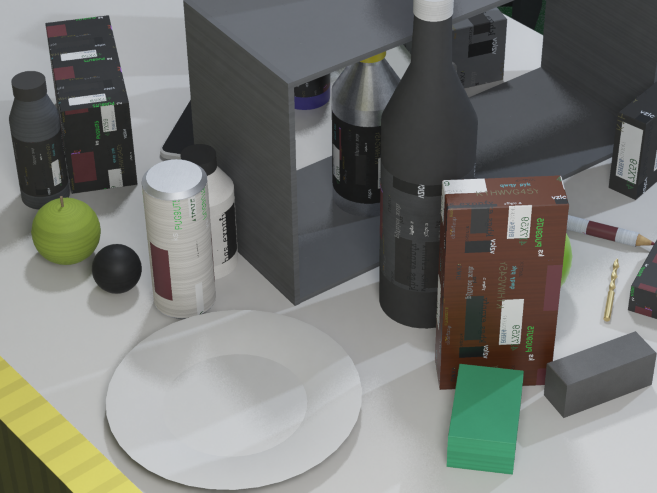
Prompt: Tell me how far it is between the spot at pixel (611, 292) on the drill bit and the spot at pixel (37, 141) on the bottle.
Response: About 52 cm.

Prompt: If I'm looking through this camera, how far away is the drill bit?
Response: It's about 139 cm away.

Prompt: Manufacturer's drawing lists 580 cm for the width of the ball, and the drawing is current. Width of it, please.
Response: That 580 cm doesn't fit this picture. I'd estimate 4 cm.

